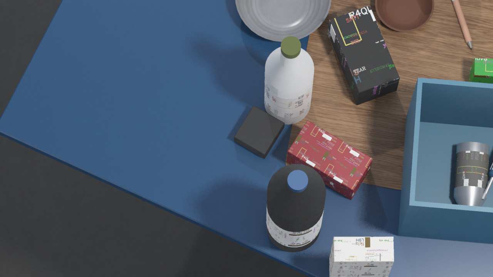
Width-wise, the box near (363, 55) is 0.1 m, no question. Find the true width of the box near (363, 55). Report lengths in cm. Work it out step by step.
Physical size = 10.0 cm (as stated)
No estimate is needed, so the answer is 10.0 cm.
